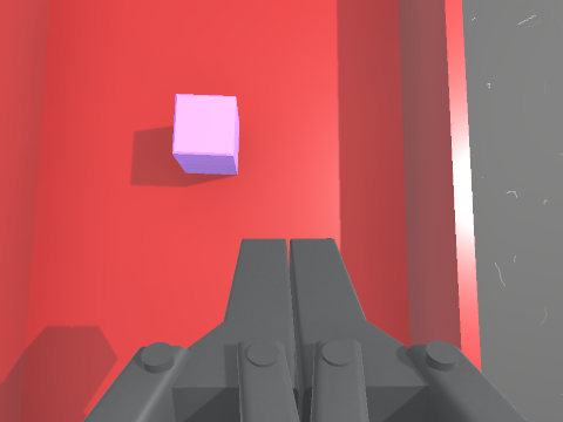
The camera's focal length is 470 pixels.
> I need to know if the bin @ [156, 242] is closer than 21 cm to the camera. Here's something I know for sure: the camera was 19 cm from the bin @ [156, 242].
Yes
